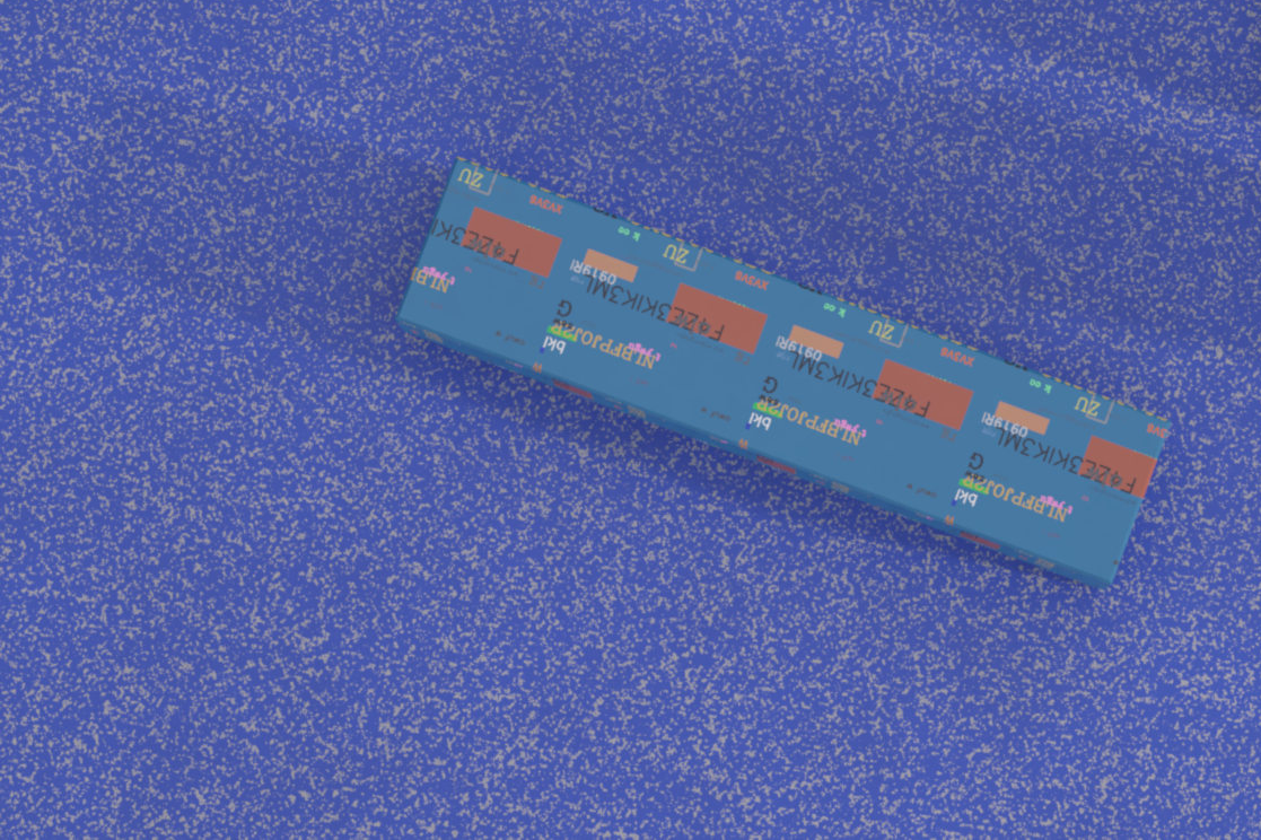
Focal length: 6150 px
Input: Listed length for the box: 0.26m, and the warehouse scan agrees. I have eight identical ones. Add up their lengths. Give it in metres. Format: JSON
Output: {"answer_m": 2.08}
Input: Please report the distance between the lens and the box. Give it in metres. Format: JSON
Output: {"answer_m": 2.1}
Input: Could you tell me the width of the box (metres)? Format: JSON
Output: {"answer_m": 0.06}
